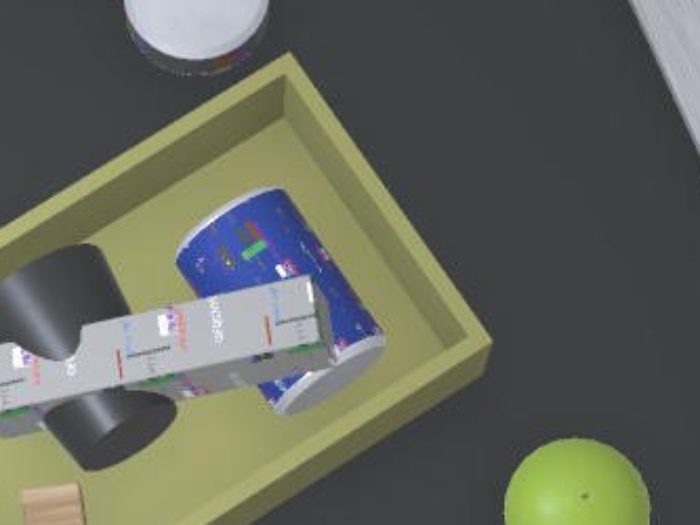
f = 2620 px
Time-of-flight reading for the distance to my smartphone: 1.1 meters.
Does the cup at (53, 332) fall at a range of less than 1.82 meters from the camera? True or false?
true
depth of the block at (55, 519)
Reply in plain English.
The block at (55, 519) is at a depth of 1.42 meters.
